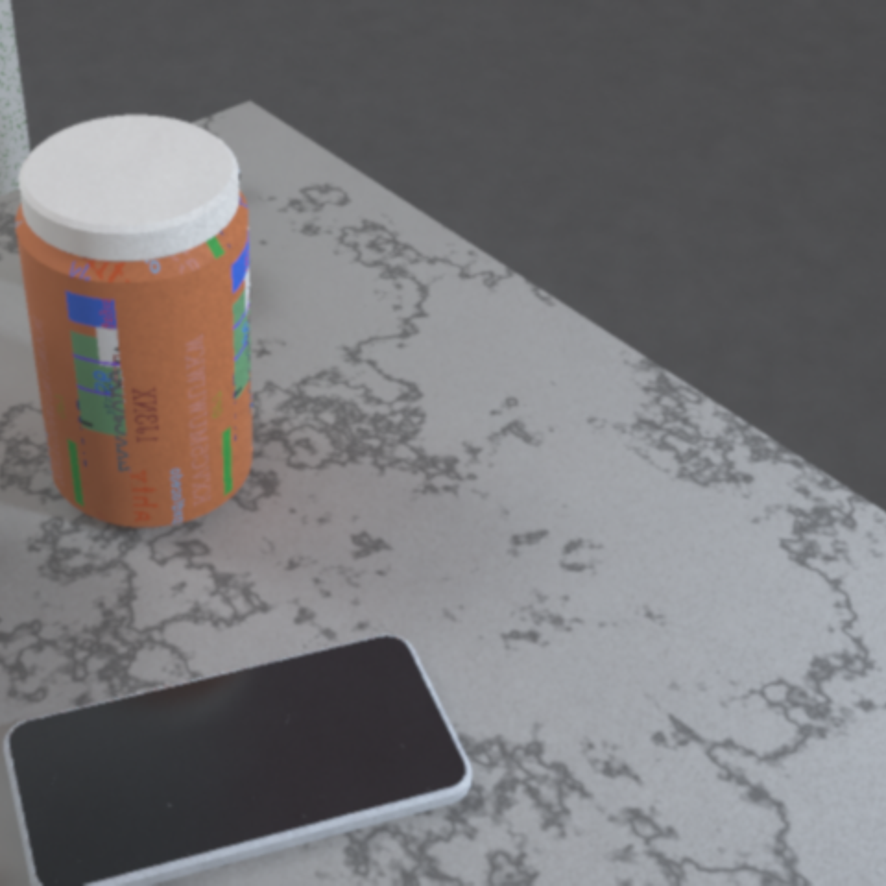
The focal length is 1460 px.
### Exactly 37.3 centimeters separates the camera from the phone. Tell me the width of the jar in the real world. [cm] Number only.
6.1

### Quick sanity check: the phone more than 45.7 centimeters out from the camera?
No.

